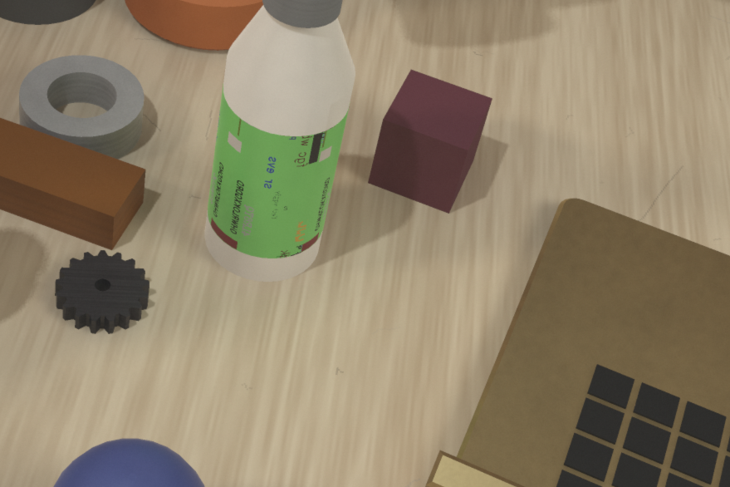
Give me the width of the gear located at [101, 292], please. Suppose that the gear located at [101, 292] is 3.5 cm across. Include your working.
True size = 3.5 cm (given)
There's nothing to calculate: the width is 3.5 cm.
